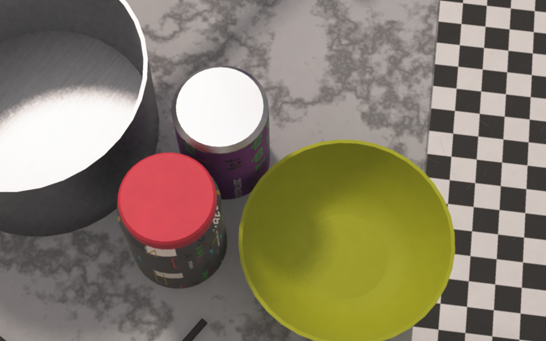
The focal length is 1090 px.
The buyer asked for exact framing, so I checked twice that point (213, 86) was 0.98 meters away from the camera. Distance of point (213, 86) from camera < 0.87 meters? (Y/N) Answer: N
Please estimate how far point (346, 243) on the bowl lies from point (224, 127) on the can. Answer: 0.182 meters
